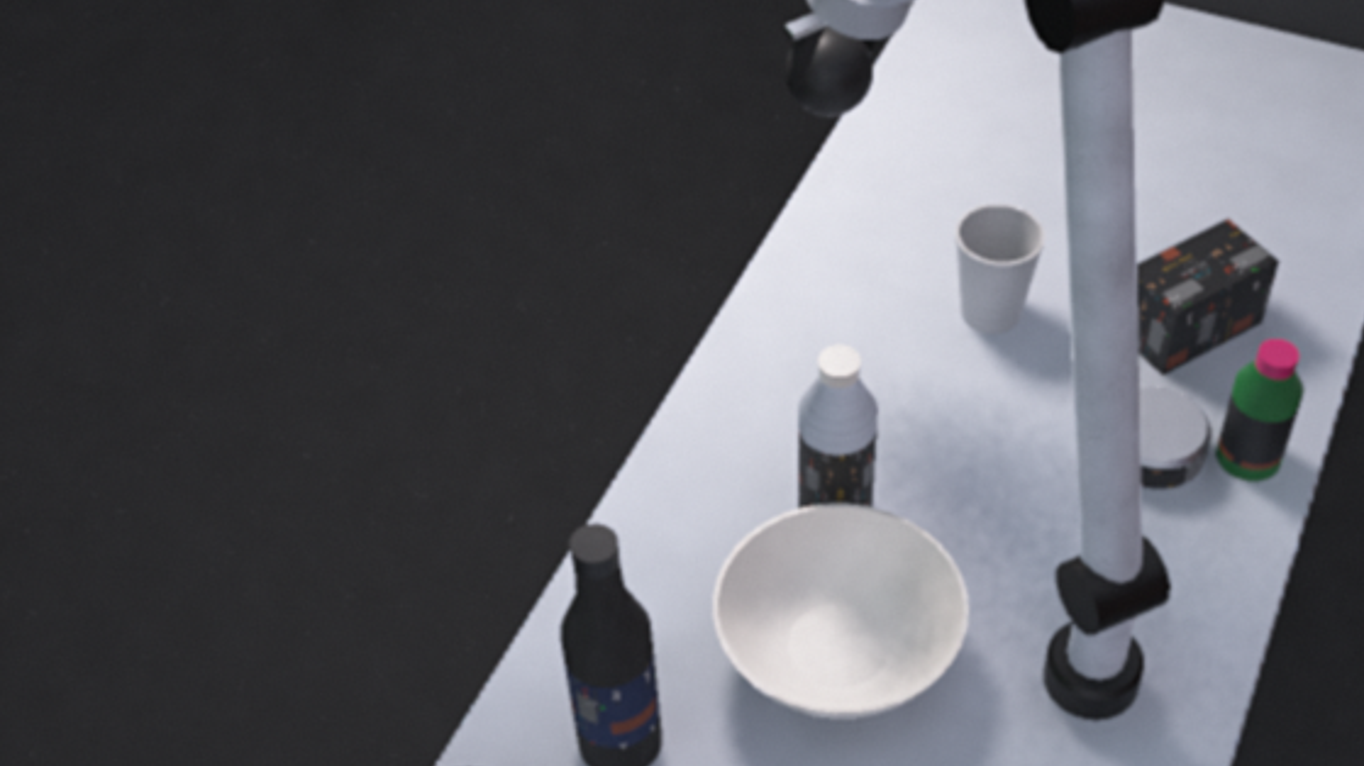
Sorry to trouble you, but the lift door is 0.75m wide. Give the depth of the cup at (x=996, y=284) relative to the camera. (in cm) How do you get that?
Physical size ~ 10.8 cm
Edges: (999, 203), (999, 332)
Size in pixels = 332 - 203 = 129 px
Focal length ~ 1830 px
Depth = focal length * physical size / size in pixels = 1830 * 10.8 / 129 = 153.2 cm
